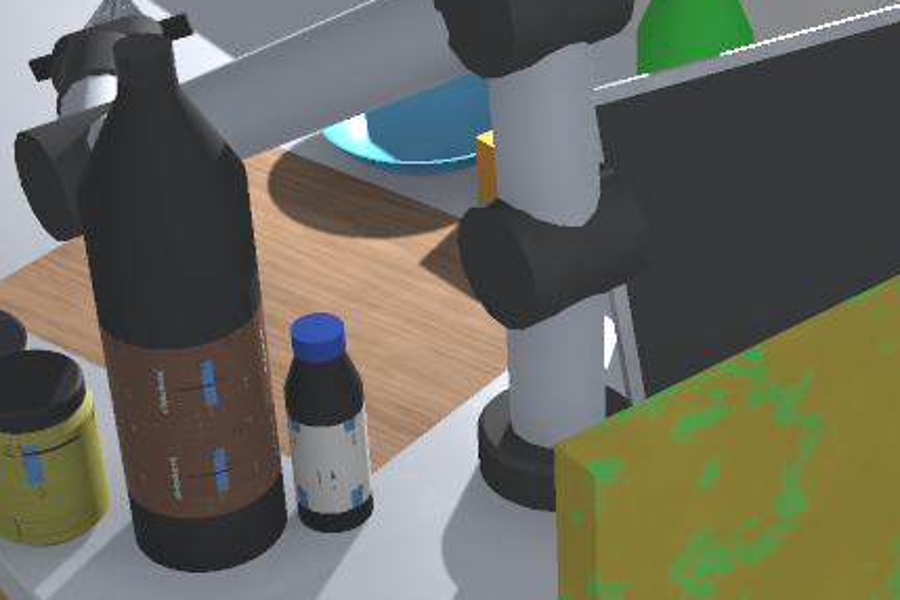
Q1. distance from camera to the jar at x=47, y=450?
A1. 118.9 cm.

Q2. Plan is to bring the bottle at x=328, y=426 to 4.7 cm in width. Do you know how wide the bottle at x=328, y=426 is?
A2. 4.3 cm.

